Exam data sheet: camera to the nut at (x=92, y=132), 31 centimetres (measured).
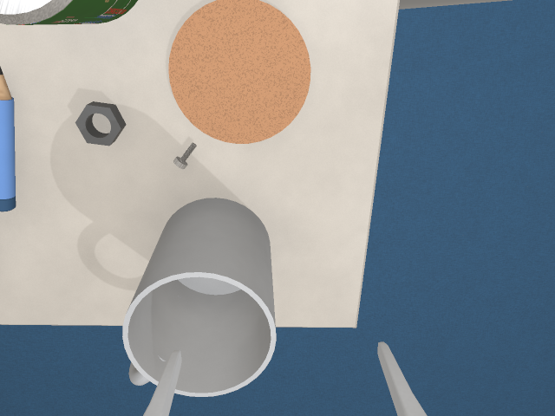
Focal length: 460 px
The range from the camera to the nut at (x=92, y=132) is 31 centimetres.
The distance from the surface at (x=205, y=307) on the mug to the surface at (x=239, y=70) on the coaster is 17.7 centimetres.
